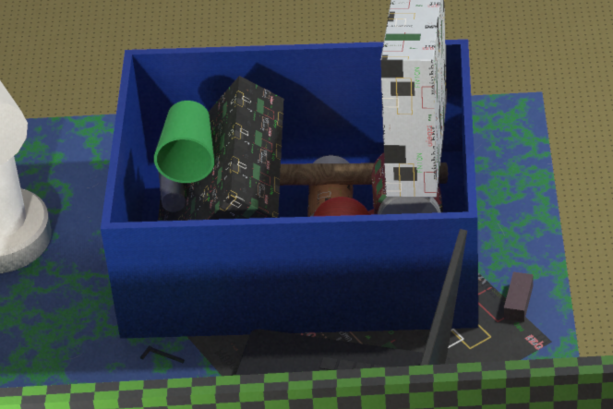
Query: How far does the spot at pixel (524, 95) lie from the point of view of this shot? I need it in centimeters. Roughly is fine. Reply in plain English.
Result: Relative to the camera, the spot at pixel (524, 95) sits at a depth of 264 centimeters.
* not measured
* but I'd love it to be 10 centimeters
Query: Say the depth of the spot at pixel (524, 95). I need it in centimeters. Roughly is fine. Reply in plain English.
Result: The spot at pixel (524, 95) is at a depth of 264 centimeters.
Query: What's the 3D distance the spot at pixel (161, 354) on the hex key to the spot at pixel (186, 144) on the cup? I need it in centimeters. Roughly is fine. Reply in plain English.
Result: Going straight from the spot at pixel (161, 354) on the hex key to the spot at pixel (186, 144) on the cup covers 24 centimeters.
